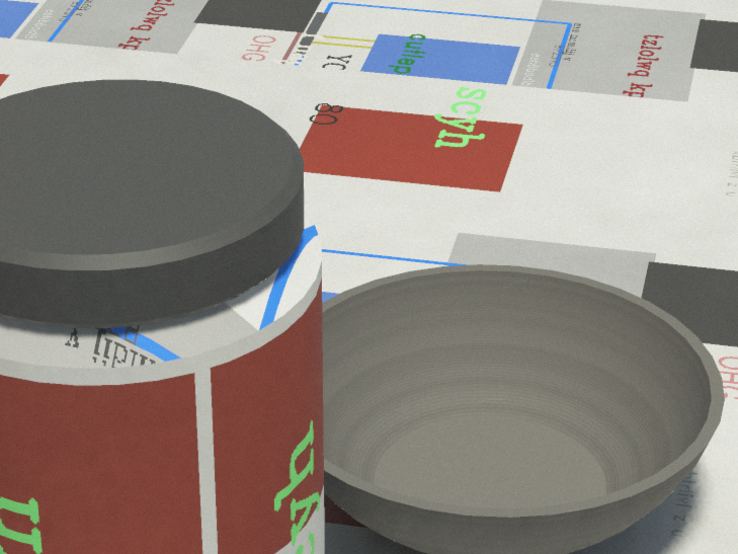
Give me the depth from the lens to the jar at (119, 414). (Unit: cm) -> around 40 cm
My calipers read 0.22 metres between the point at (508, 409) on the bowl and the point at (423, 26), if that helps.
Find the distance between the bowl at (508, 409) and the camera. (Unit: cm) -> around 50.9 cm
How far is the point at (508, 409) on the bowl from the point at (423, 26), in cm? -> 22 cm
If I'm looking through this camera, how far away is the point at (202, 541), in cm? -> around 38.5 cm
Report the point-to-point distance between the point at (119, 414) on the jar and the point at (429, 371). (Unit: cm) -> around 15.4 cm
